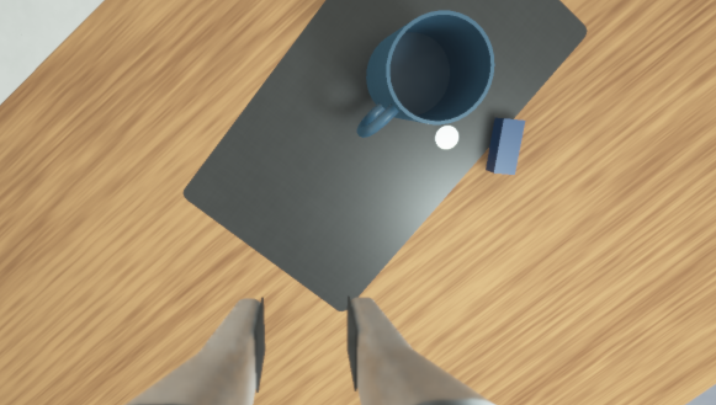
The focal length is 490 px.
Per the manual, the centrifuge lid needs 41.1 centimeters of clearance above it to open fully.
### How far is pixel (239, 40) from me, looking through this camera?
About 48.4 centimeters.

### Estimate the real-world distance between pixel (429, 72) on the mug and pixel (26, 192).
About 43.6 centimeters.

